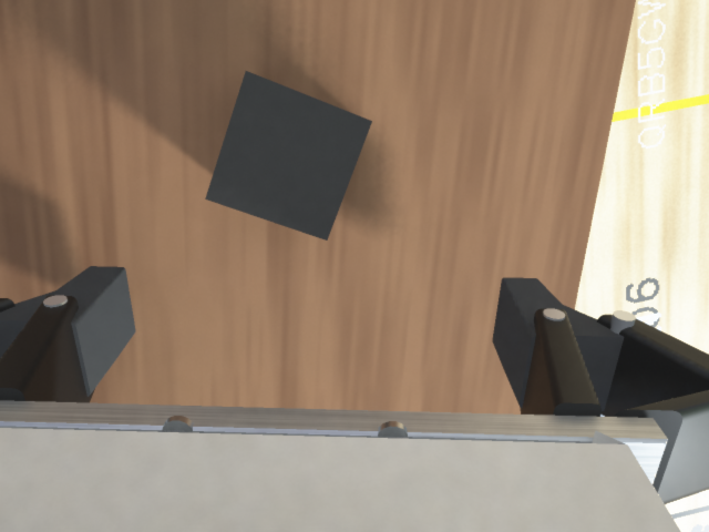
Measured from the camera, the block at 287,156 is 12.3 cm away.
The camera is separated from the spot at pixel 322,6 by 14.1 cm.
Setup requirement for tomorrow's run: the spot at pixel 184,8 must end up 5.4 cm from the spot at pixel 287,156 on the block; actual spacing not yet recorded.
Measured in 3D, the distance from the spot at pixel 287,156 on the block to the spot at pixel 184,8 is 5 cm.
